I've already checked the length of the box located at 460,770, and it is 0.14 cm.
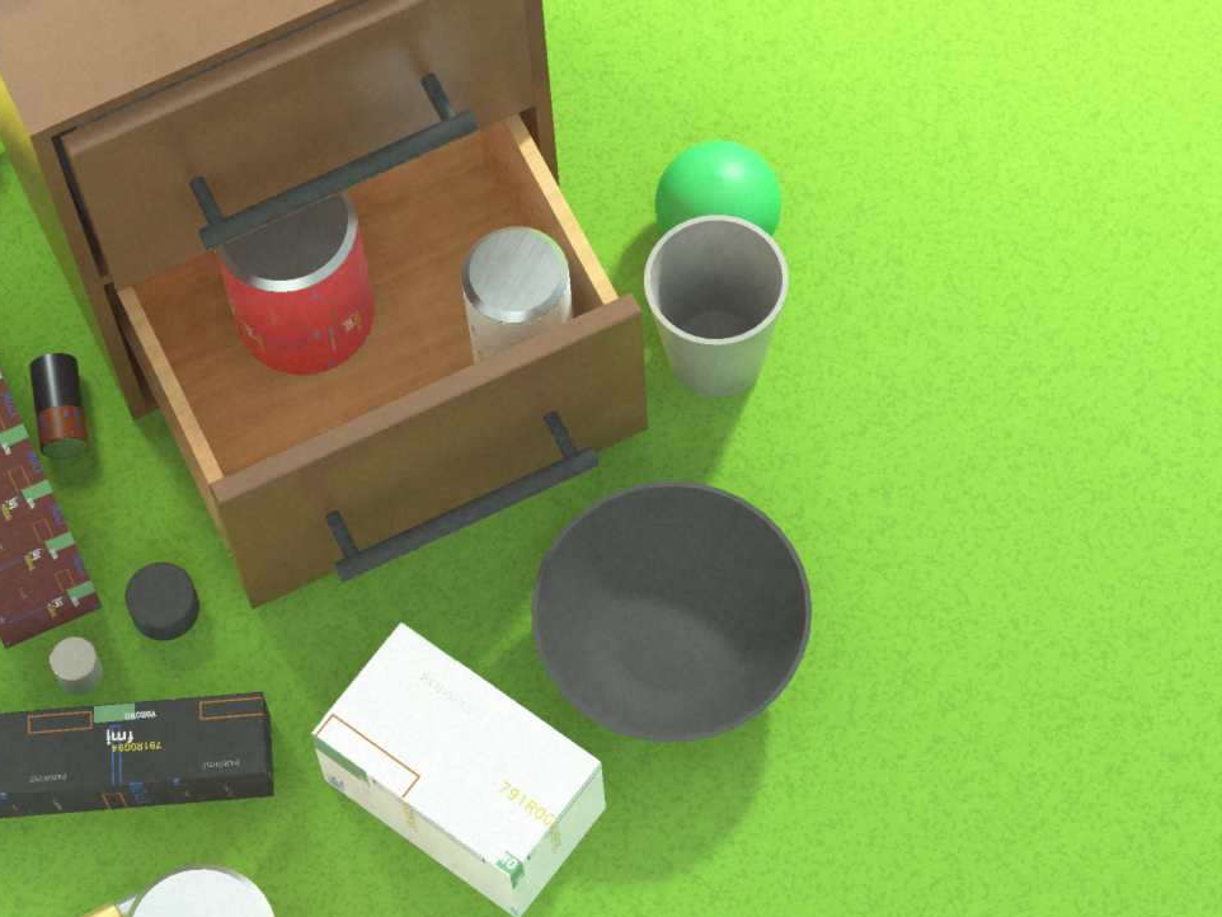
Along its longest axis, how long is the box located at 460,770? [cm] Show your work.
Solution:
0.14 cm can't be right, so I'll go by the picture.
Distance from the camera ≈ 185.9 cm
Edges: (348, 688), (572, 850)
Size in pixels = √((572 − 348)² + (850 − 688)²) = 276 px
Focal length ≈ 3760 px
True size = distance from the camera × size in pixels ÷ focal length = 185.9 × 276 ÷ 3760 = 13.6 cm
